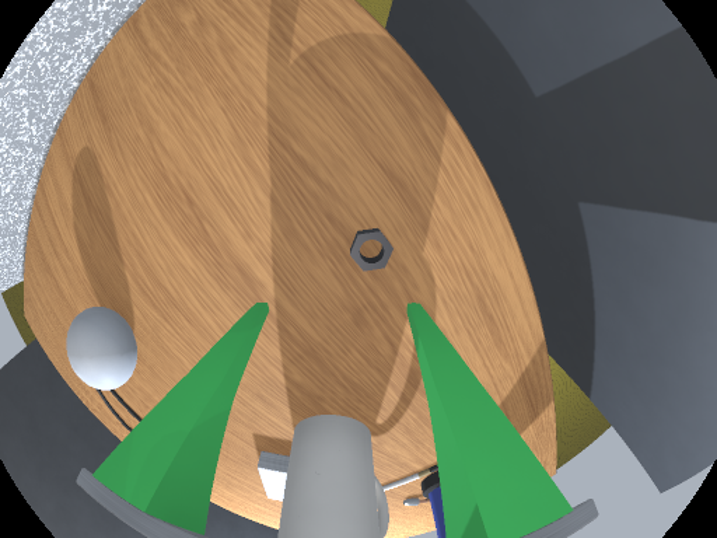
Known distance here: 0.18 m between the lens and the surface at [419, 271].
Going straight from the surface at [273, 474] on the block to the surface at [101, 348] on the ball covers 0.252 m.
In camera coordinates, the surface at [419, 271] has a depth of 0.18 m.
